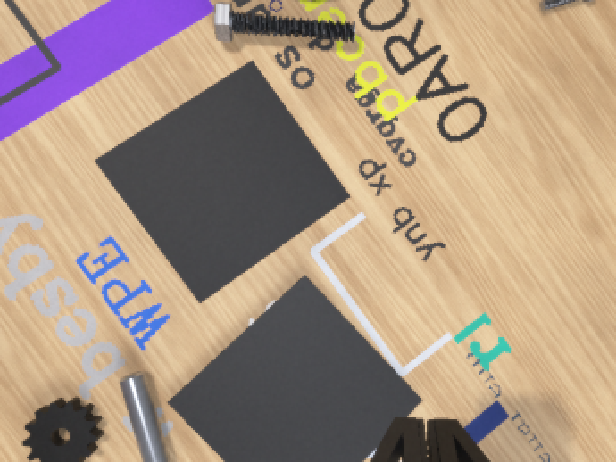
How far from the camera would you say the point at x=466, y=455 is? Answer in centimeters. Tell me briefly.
Maybe 10.4 cm.
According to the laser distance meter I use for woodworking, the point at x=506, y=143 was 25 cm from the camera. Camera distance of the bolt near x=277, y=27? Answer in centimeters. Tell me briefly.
Depth: 24.2 cm.
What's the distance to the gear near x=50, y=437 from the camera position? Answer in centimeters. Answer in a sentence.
The camera is 23.7 cm from the gear near x=50, y=437.
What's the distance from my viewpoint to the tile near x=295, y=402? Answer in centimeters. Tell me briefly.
24.1 cm.
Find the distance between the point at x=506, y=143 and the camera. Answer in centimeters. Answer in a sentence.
The stated value is 25 cm.
